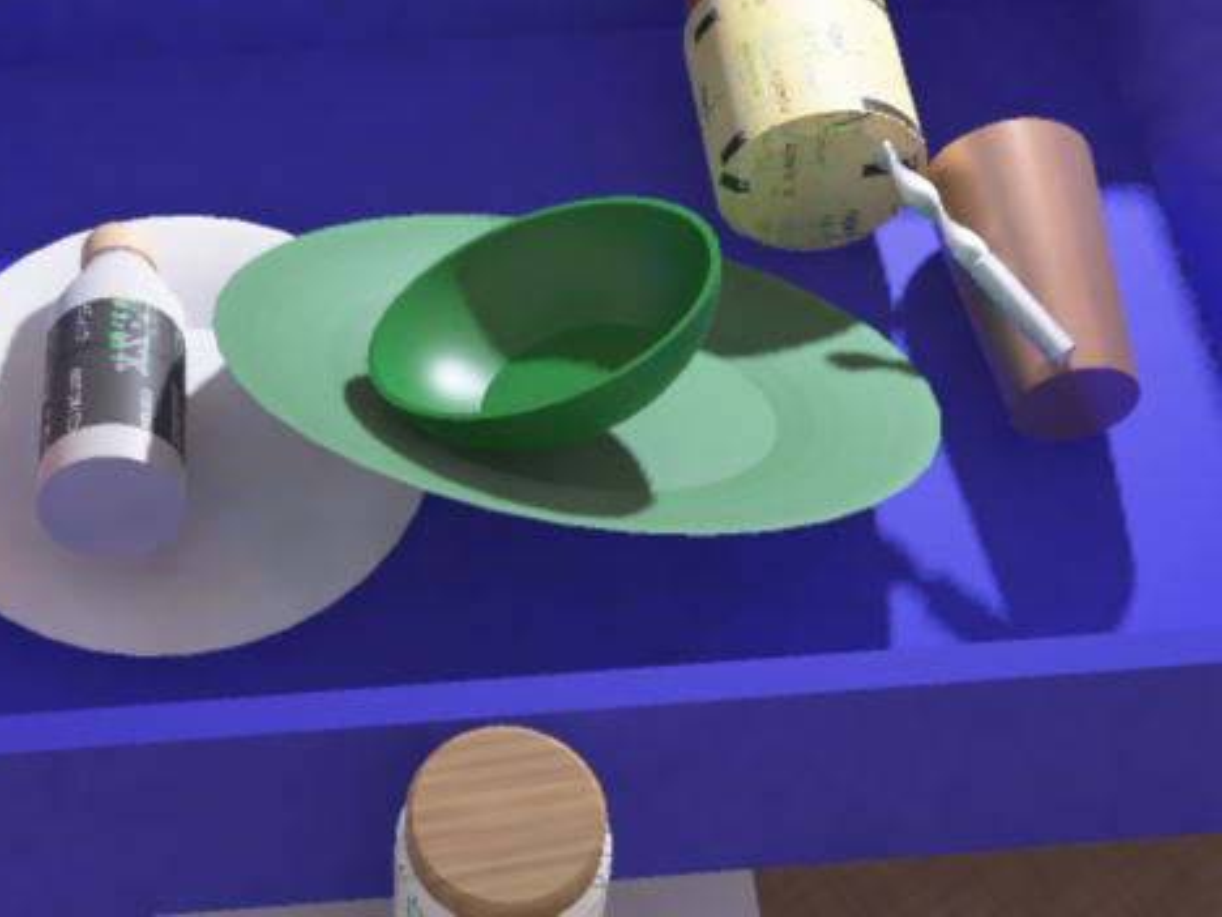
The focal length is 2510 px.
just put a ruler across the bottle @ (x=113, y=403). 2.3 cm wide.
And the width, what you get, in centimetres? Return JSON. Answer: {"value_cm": 2.3}
